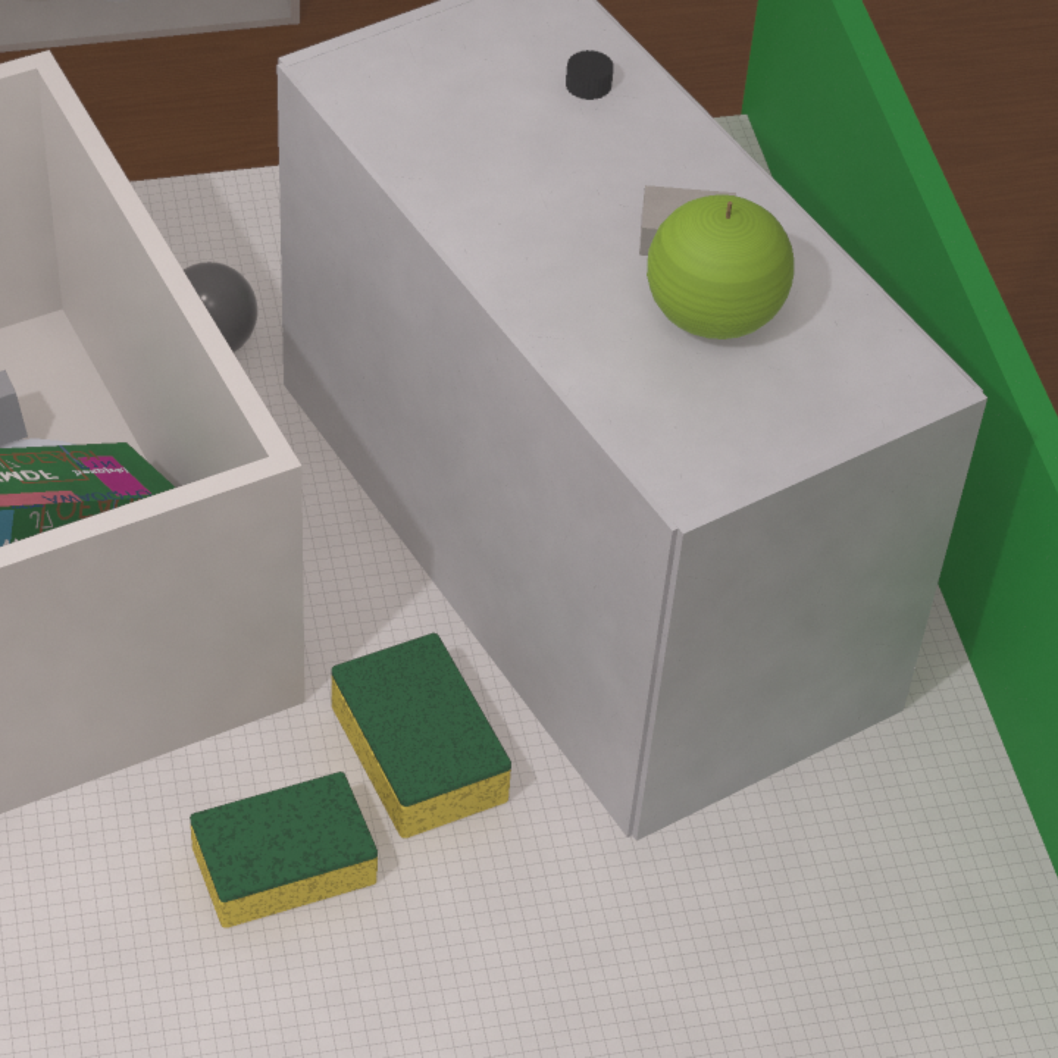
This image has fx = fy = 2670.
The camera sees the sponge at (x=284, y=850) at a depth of 5 ft.
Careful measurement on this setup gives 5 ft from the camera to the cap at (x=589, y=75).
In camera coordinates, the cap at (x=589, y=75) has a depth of 5 ft.
